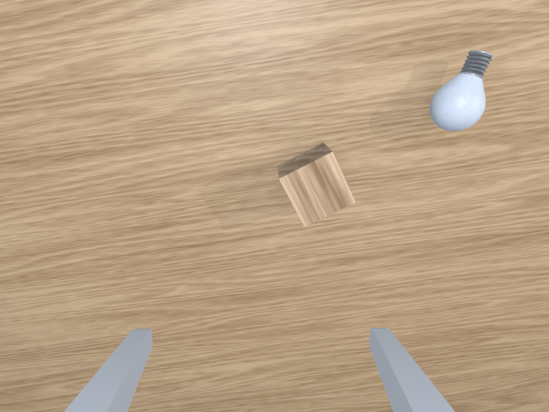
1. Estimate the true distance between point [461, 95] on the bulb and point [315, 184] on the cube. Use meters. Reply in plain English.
A string stretched from point [461, 95] on the bulb to point [315, 184] on the cube would measure 0.101 meters.
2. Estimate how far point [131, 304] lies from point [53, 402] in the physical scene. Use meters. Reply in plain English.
Point [53, 402] and point [131, 304] are 0.142 meters apart.
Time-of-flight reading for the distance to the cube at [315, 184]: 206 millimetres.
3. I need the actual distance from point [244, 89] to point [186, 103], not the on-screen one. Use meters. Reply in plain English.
The segment joining point [244, 89] and point [186, 103] has a length of 0.041 meters.
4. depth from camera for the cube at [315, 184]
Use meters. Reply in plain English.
The camera is separated from the cube at [315, 184] by 0.206 meters.
